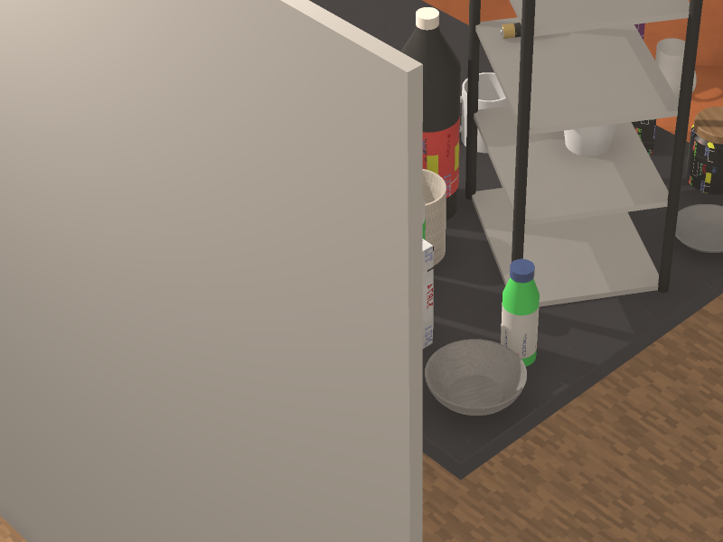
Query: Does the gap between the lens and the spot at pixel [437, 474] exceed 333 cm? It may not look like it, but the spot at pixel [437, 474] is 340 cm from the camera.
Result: yep
